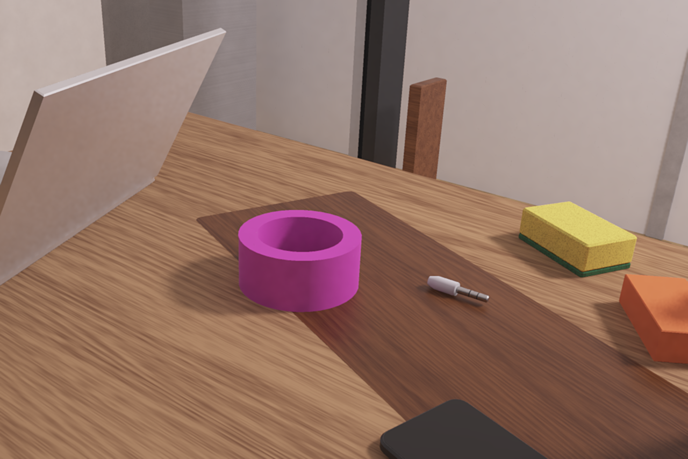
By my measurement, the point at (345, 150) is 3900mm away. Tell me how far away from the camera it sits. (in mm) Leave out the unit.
3900
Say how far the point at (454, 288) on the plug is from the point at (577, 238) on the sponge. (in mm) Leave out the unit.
142
